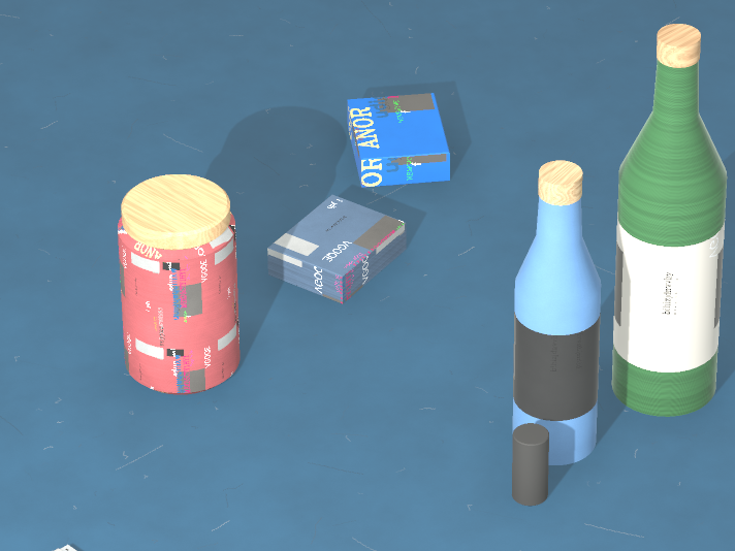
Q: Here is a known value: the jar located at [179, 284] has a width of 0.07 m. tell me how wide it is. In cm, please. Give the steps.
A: Physical size = 7.0 cm (your figure)
There's nothing to calculate: the width is 7.0 cm.
